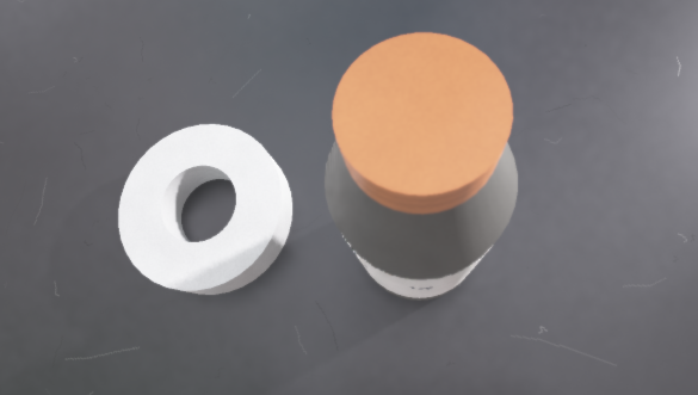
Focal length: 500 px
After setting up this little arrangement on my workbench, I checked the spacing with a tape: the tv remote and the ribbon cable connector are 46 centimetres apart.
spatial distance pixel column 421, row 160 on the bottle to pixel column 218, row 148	14.1 centimetres
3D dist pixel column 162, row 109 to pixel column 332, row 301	12.2 centimetres
